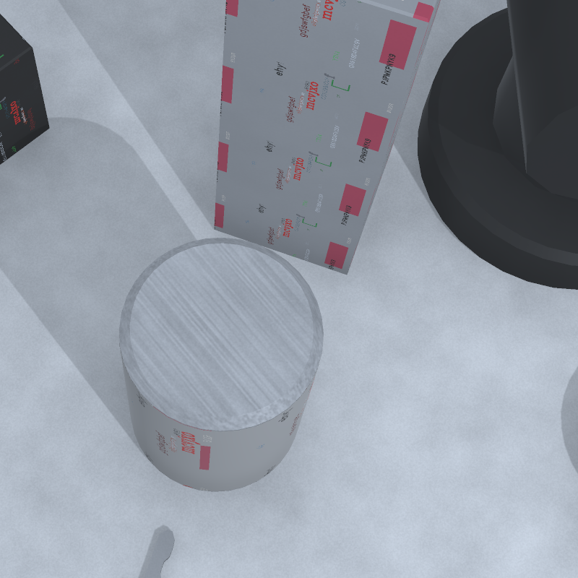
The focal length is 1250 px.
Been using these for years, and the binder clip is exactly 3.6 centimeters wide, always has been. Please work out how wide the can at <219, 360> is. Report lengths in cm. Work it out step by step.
Distance from the camera ≈ 44.6 cm
Edge pixels: (119, 332), (309, 393)
Size in pixels = √((309 − 119)² + (393 − 332)²) = 200 px
Actual size = distance from the camera × size in pixels / focal length = 44.6 × 200 / 1250 = 7.1 cm
